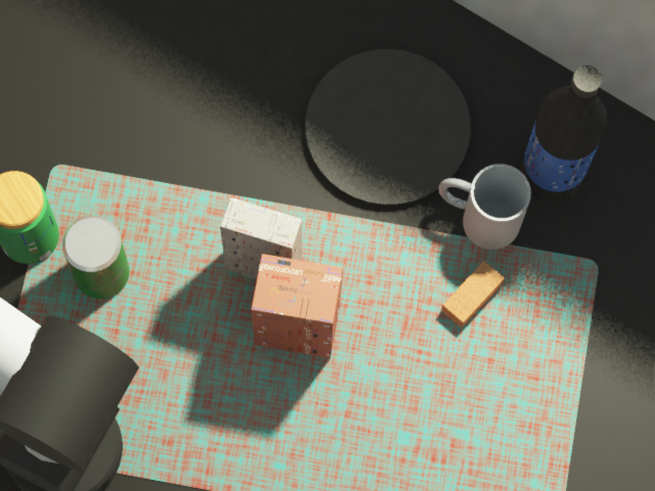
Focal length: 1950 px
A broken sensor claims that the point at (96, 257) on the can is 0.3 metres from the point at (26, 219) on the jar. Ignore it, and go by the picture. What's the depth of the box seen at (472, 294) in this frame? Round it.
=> approximately 2.3 metres
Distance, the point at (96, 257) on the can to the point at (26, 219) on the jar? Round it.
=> approximately 0.1 metres
